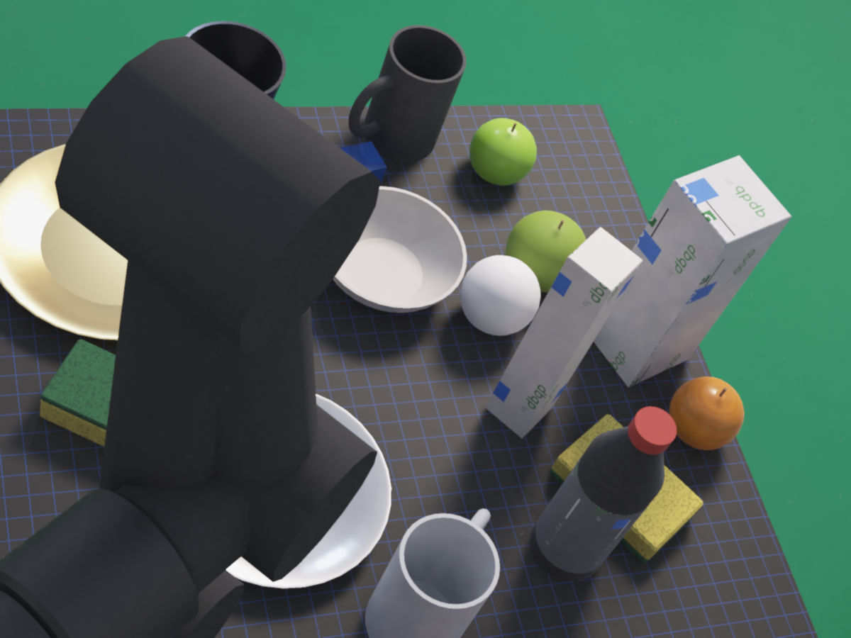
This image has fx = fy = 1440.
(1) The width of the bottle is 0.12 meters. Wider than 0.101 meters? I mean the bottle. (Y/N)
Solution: Y
